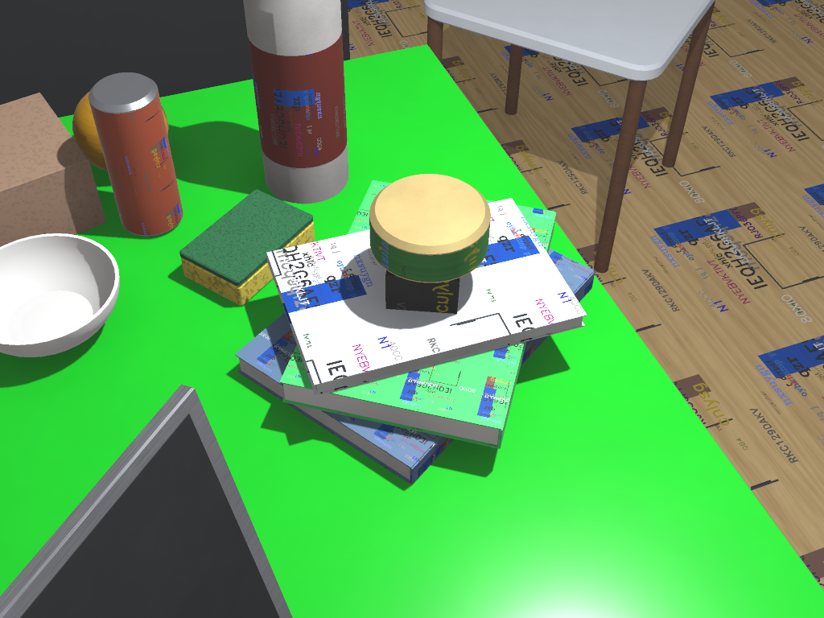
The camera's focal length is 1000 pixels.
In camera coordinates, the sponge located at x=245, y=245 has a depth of 31.8 inches.
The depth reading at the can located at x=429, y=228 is 26.8 inches.
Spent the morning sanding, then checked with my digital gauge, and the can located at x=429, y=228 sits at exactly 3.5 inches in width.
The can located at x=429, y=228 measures 3.5 inches across.
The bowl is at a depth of 34.1 inches.
